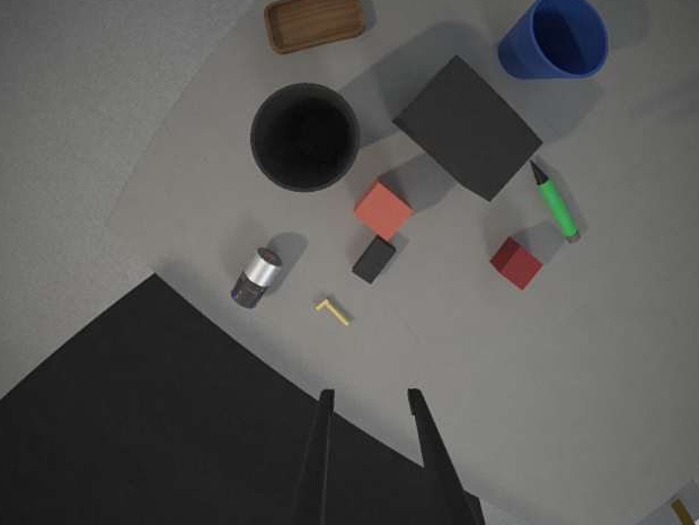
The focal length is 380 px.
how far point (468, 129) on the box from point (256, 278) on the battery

about 0.25 m

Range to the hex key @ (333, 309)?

about 0.42 m

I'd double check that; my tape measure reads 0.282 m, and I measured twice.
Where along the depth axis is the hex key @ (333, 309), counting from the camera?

0.282 m

